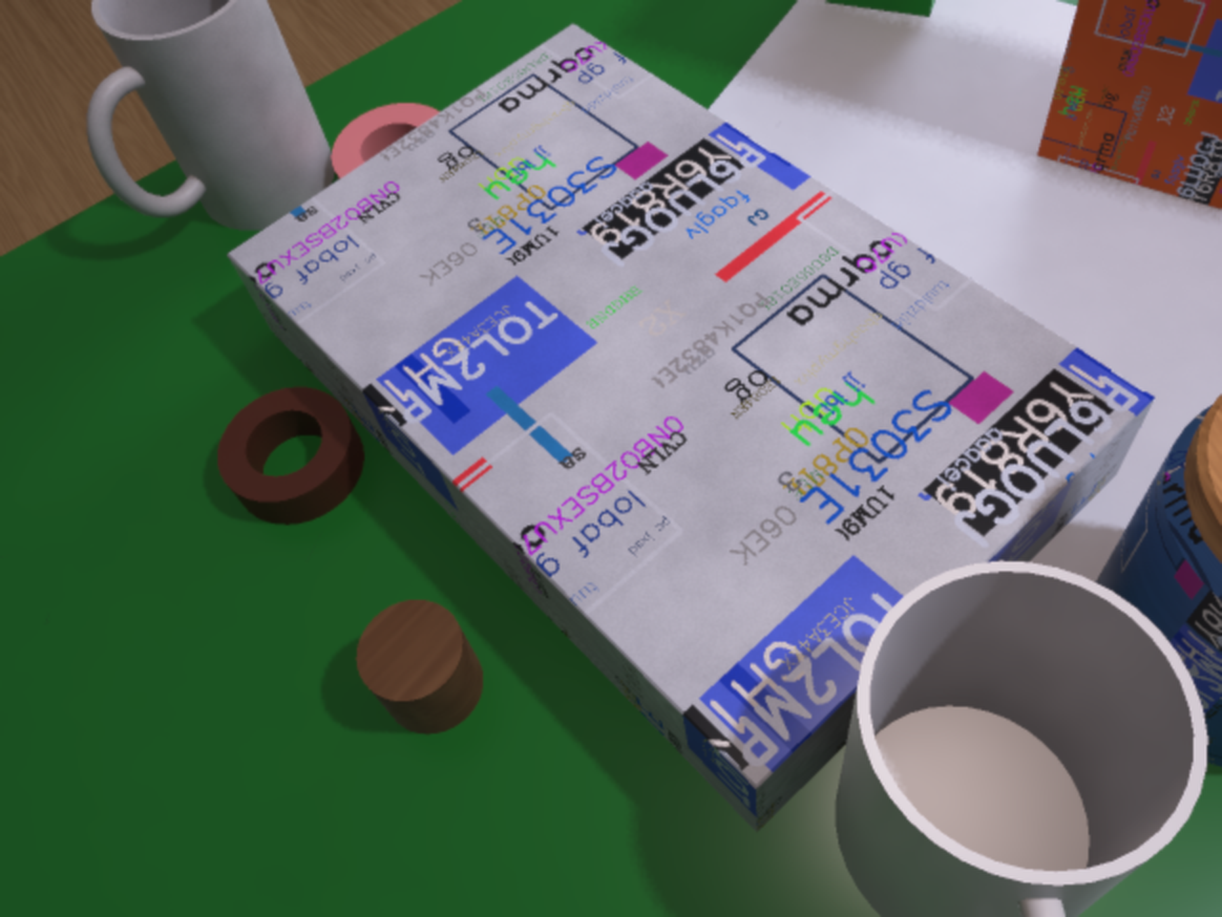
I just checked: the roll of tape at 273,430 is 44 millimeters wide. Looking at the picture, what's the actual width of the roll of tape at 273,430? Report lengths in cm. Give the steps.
True size ~ 4.4 cm (as stated)
No estimate is needed, so the answer is 4.4 cm.
